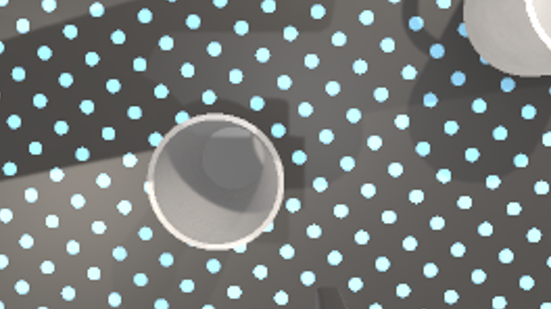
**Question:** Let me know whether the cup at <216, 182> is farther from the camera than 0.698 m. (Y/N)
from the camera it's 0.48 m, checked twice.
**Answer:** N

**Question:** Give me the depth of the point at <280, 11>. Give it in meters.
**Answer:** about 0.468 m

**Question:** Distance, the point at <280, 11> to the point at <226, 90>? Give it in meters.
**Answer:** about 0.08 m

